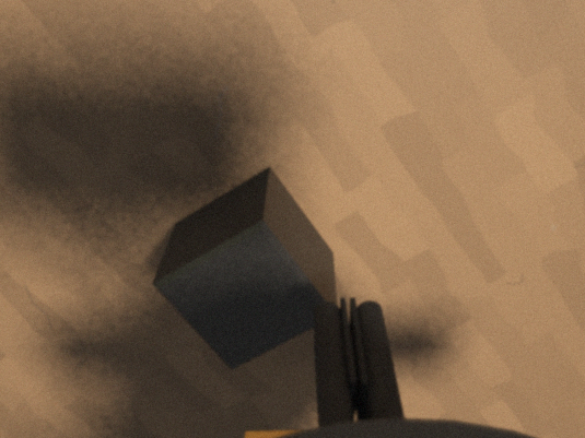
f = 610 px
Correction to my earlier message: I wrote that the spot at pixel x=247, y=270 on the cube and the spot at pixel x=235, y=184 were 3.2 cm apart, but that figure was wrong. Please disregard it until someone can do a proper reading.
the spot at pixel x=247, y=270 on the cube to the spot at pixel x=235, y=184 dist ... 3.3 cm.
